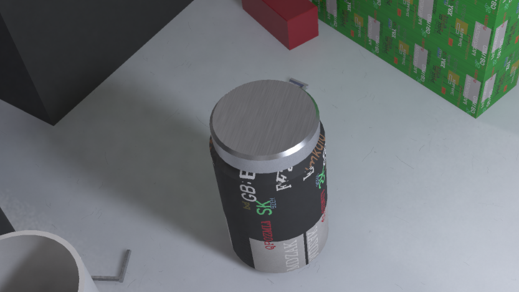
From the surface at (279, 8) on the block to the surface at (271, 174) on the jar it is 255 mm.
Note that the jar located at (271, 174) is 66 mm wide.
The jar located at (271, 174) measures 66 mm across.
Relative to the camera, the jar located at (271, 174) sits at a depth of 387 mm.
